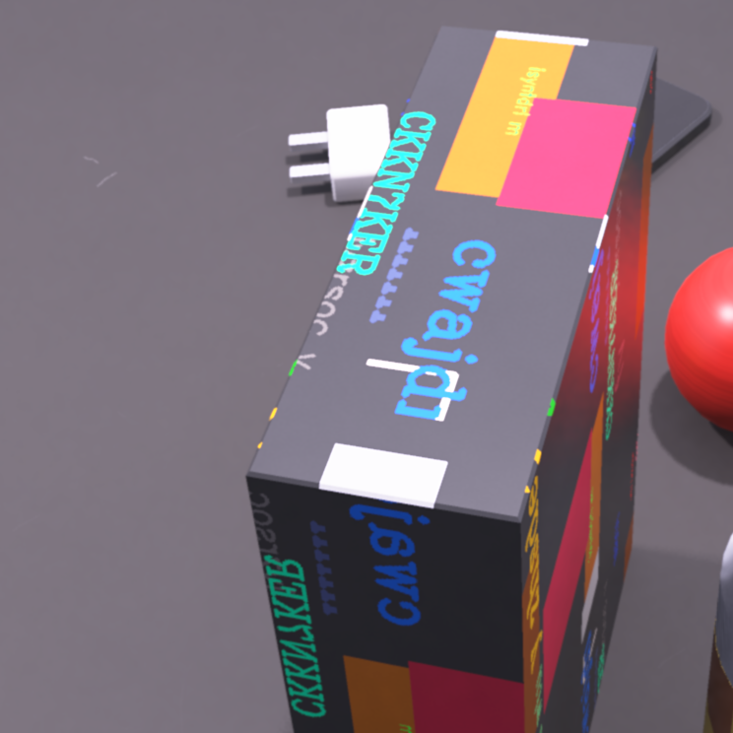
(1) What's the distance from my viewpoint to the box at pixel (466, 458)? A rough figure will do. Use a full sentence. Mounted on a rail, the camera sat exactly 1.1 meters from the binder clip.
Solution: Measured from the camera, the box at pixel (466, 458) is 0.37 meters away.
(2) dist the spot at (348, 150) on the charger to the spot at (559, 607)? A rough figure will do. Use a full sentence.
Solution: The straight-line distance between the spot at (348, 150) on the charger and the spot at (559, 607) is 0.35 meters.
